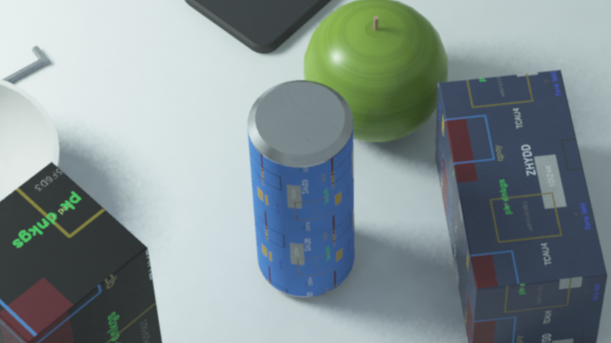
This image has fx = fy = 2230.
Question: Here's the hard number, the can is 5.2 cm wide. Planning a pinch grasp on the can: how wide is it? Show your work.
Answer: Physical size = 5.2 cm (from the question)
Answer: 5.2 cm
